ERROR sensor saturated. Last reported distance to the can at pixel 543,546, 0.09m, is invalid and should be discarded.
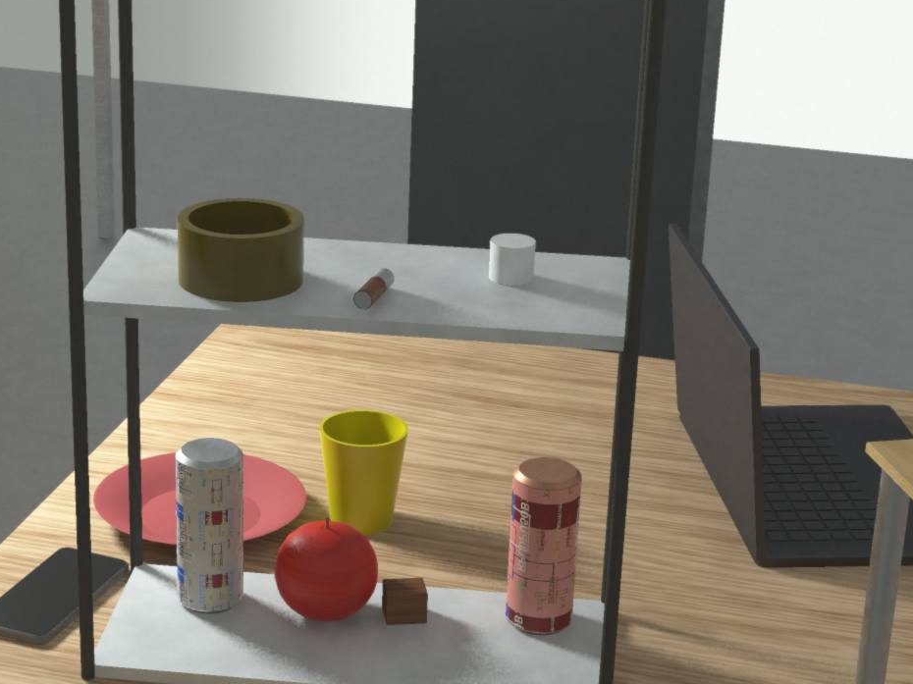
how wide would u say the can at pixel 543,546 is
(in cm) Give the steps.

Distance from the camera ~ 159.5 cm
Edges: (509, 543), (576, 548)
Size in pixels = sqrt((576 - 509)**2 + (548 - 543)**2) = 67 px
Focal length ~ 2050 px
Physical size = distance from the camera * size in pixels / focal length = 159.5 * 67 / 2050 = 5.2 cm
